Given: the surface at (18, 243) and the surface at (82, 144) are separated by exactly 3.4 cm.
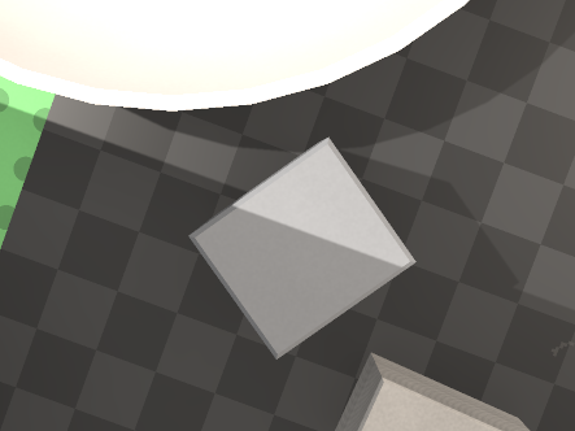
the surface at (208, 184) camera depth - 19.4 cm
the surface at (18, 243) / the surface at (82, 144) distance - 3.4 cm
